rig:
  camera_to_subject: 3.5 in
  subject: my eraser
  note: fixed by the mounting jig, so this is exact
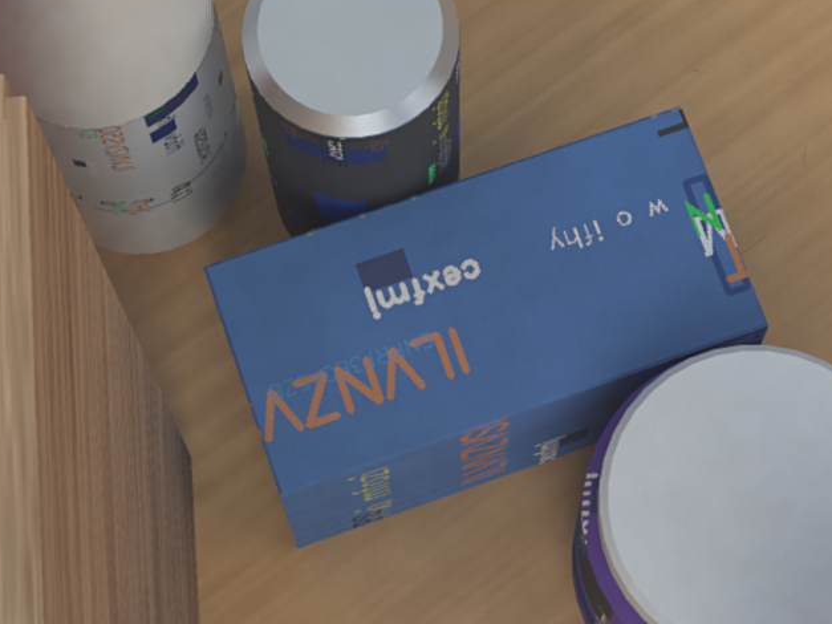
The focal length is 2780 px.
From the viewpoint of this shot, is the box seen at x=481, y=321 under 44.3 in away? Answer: yes
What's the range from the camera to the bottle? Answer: 25.2 in
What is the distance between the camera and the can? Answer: 26.4 in
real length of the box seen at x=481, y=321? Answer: 5.1 in
